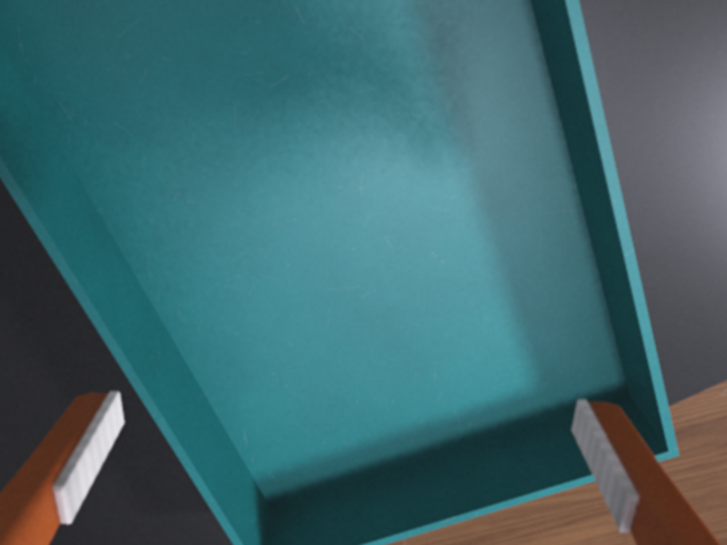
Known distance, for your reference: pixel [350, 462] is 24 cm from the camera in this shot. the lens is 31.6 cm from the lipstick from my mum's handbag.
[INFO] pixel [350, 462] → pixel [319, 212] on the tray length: 9.8 cm
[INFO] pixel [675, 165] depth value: 19.9 cm
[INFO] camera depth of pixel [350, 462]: 24 cm
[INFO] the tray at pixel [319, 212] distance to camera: 19.9 cm
